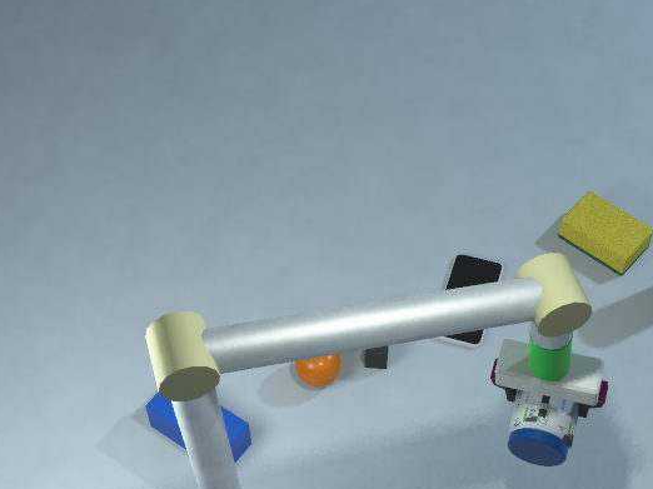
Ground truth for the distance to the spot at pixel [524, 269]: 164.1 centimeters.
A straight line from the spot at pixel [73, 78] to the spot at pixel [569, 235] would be 113.8 centimeters long.
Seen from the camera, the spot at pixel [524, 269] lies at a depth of 164.1 centimeters.
